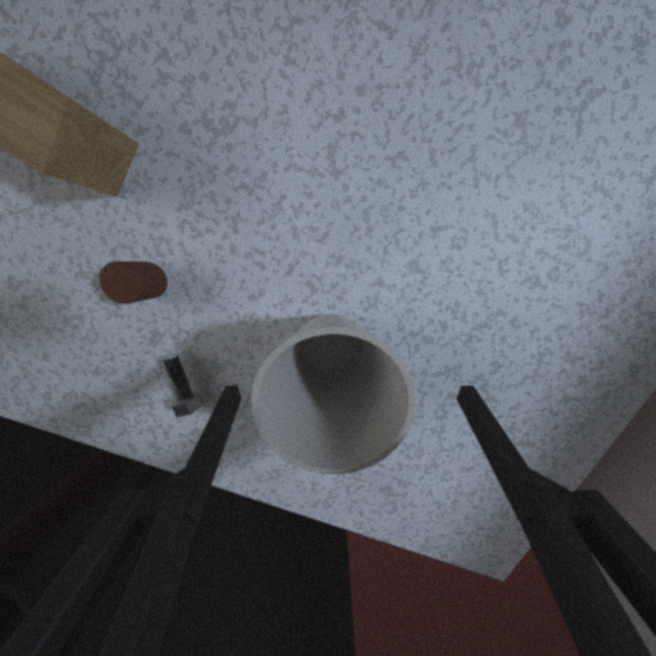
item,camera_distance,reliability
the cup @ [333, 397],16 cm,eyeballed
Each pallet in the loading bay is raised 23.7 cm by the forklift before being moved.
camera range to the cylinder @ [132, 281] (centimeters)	15.8
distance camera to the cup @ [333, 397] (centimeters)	17.4
